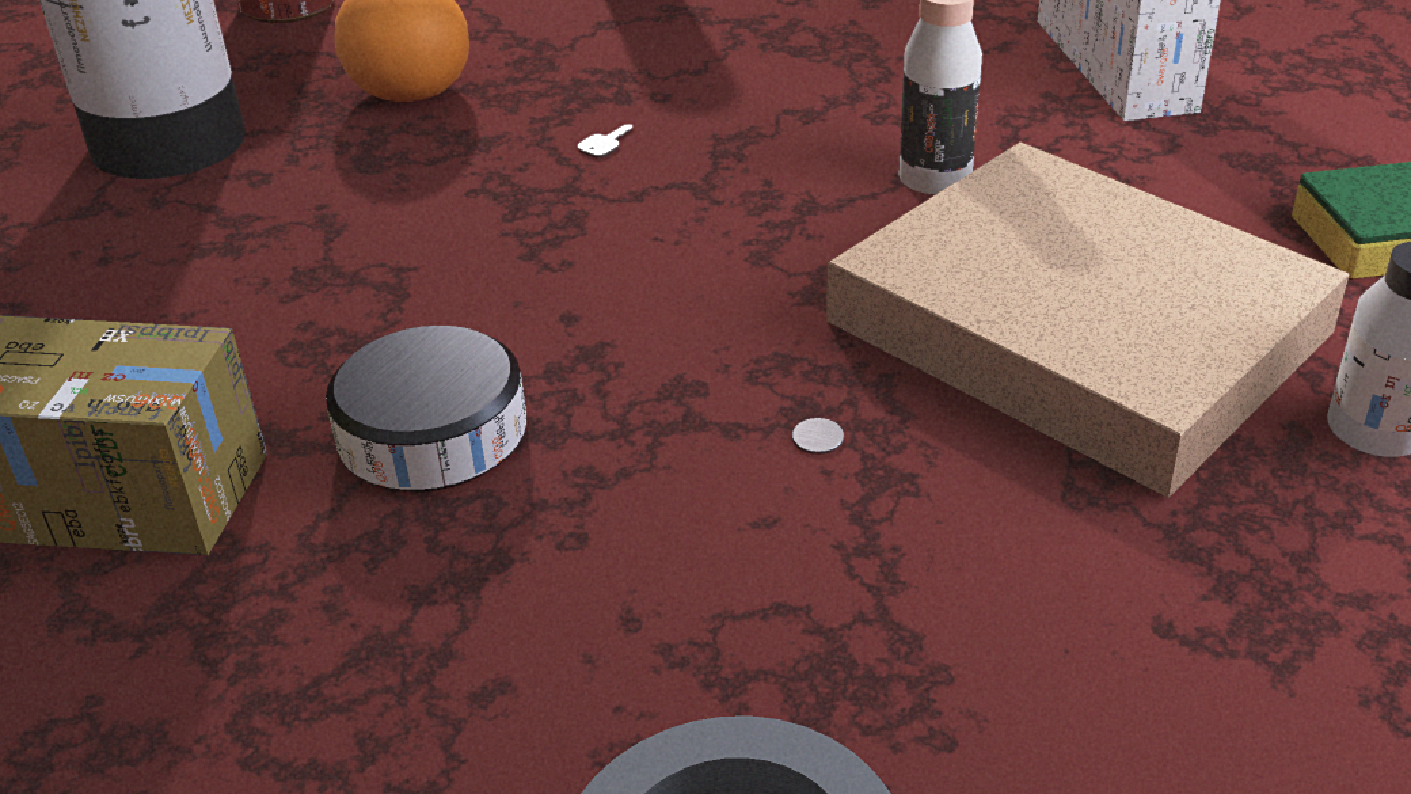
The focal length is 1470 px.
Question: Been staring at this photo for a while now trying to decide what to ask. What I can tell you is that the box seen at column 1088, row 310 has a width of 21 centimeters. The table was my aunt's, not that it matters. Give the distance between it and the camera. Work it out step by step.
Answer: Real size ≈ 21.0 cm (as stated)
Edge pixels: (914, 208), (1272, 393)
Size in pixels = √((1272 - 914)² + (393 - 208)²) = 403 px
Distance from the camera = focal length · real size / size in pixels = 1470 · 21.0 / 403 = 76.6 cm
